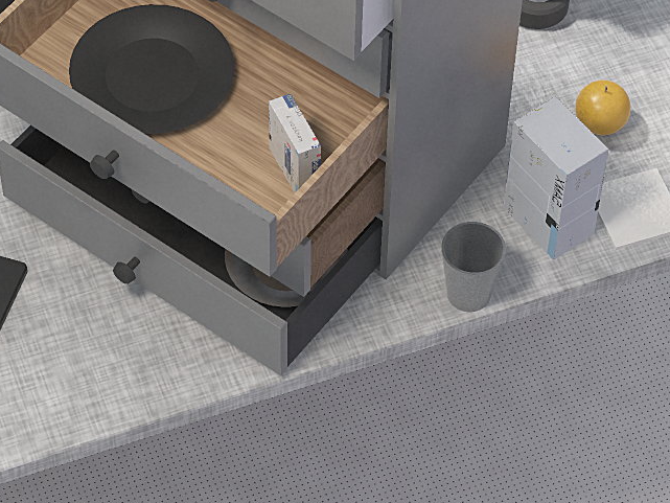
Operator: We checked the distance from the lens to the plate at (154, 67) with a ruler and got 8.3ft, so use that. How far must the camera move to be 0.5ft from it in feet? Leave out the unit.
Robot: 7.8
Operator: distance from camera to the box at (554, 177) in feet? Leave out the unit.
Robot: 8.4
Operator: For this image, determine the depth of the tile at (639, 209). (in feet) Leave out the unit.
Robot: 8.9
